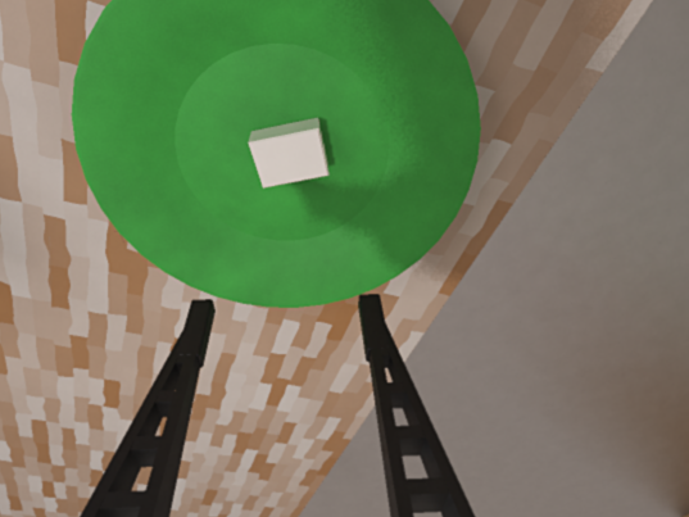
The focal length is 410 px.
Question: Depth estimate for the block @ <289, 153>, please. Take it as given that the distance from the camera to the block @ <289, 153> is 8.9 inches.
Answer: Depth: 8.9 inches.

